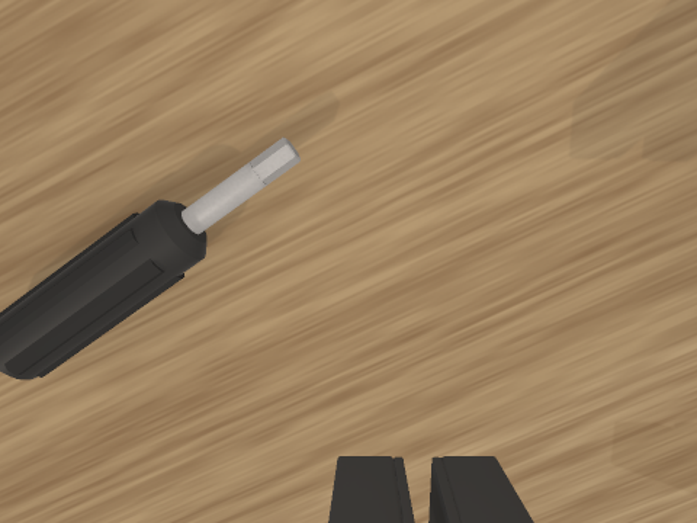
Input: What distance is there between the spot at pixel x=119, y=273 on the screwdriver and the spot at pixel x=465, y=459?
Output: 9 centimeters
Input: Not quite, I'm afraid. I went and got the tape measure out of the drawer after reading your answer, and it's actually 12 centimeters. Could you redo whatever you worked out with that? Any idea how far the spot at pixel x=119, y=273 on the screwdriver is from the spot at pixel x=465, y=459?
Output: 12 centimeters
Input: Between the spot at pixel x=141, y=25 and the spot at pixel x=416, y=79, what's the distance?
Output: 9 centimeters
